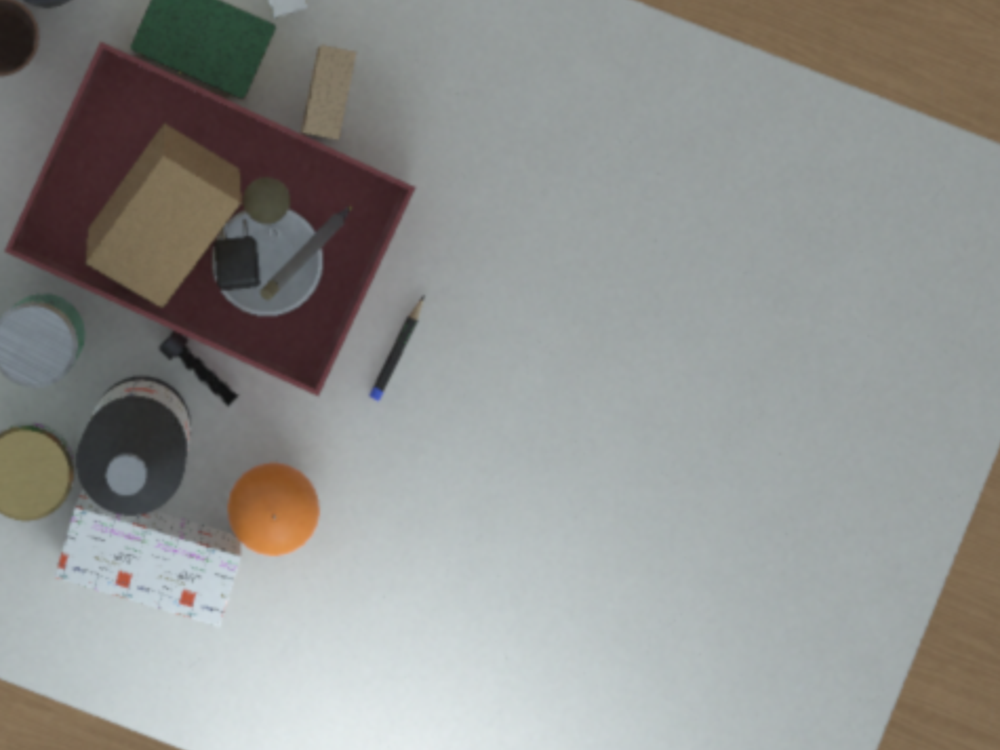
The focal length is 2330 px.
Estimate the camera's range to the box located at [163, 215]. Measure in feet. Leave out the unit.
6.5
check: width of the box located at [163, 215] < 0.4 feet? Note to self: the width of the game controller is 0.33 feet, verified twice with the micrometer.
Yes
